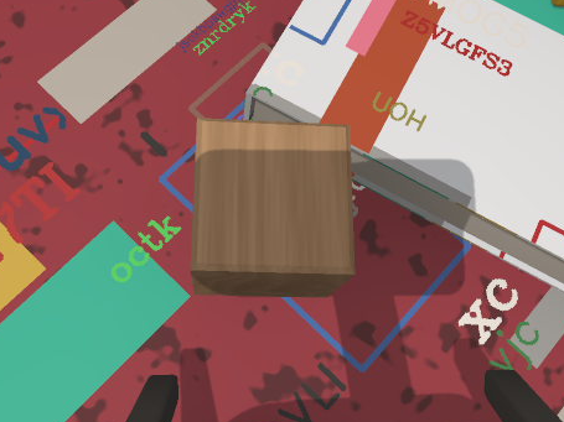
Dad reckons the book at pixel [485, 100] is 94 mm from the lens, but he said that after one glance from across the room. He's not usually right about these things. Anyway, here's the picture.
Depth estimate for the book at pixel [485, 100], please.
The camera is 172 mm from the book at pixel [485, 100].
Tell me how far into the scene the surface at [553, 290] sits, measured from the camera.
Somewhere near 179 mm.
